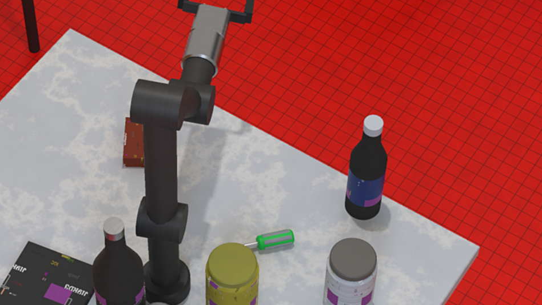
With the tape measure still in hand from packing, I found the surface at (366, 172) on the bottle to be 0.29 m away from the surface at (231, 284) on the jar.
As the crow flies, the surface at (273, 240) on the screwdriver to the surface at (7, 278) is 0.43 m.
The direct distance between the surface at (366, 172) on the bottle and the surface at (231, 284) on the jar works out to 0.29 m.
